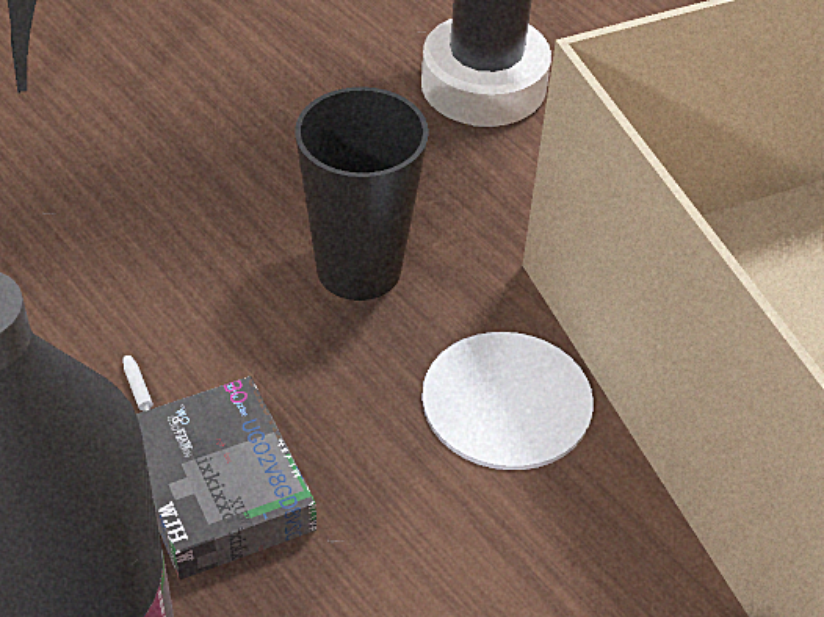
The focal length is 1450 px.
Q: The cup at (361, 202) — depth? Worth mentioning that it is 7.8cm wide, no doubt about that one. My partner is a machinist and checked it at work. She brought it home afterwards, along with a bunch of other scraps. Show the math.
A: Real size ≈ 7.8 cm, as given
Endpoints: (302, 182), (414, 203)
Apparent size = √((414 − 302)² + (203 − 182)²) = 114 px
Distance = focal length × real size ÷ apparent size = 1450 × 7.8 ÷ 114 = 99.2 cm
